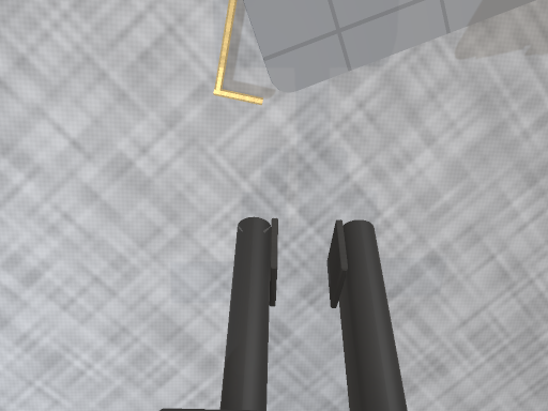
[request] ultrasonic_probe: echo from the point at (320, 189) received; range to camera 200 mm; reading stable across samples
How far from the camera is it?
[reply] In camera coordinates, the point at (320, 189) has a depth of 200 mm.
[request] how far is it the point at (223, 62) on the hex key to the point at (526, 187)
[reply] The segment joining the point at (223, 62) on the hex key and the point at (526, 187) has a length of 165 mm.
